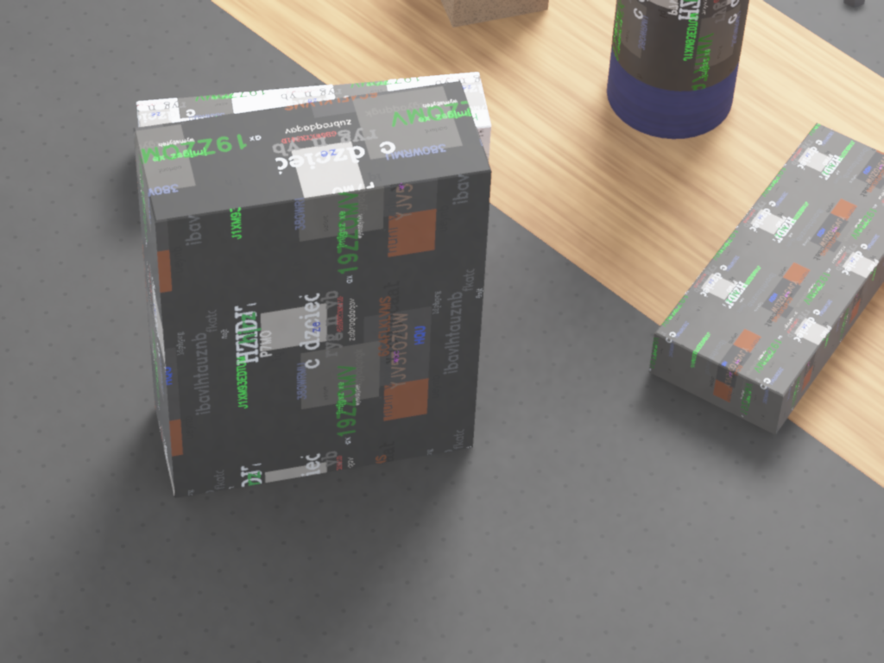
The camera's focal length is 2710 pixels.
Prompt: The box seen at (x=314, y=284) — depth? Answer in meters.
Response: Estimated at 1.31m.

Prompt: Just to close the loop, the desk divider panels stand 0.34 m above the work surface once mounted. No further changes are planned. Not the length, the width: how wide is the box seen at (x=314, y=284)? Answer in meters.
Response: Close to 0.17m.

